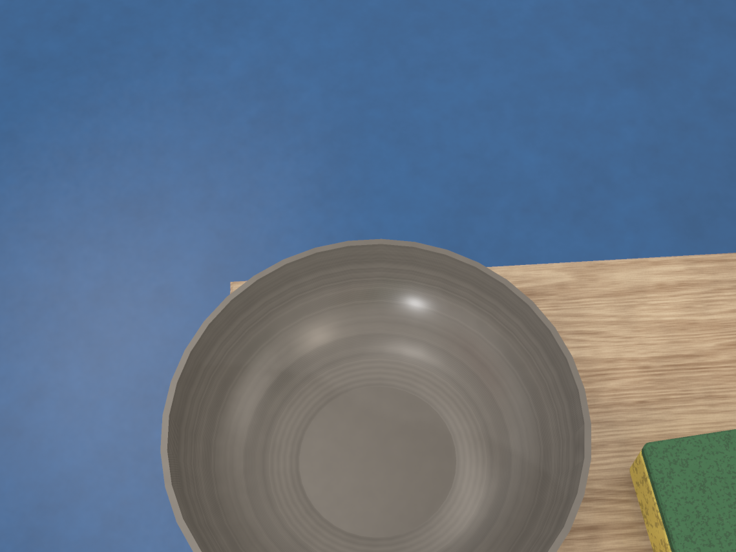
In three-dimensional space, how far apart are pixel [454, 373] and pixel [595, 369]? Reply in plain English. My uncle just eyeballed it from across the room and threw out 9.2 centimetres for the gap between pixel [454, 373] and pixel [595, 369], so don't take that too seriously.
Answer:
The vector from pixel [454, 373] to pixel [595, 369] has a length of 7.6 centimetres.
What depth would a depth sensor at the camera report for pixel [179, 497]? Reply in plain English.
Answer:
The depth of pixel [179, 497] is 42.3 centimetres.
